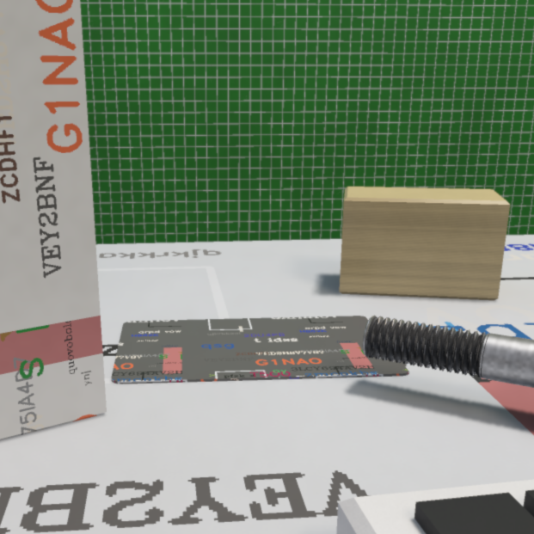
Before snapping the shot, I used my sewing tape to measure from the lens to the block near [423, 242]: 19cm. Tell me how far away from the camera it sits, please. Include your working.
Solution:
Distance from the camera = 19.0 cm (as stated)
No estimate is needed, so the answer is 19.0 cm.
